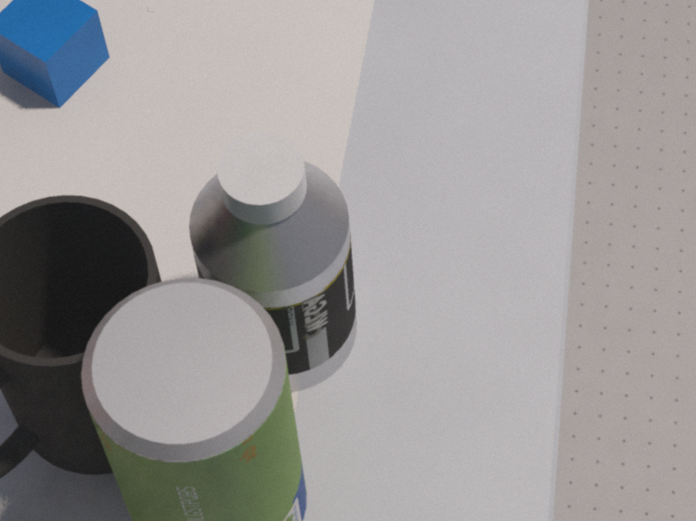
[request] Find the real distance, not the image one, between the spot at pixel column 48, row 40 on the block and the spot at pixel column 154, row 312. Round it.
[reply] 21 cm
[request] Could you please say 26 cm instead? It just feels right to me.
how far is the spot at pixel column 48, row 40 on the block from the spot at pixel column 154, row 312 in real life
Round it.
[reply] 21 cm
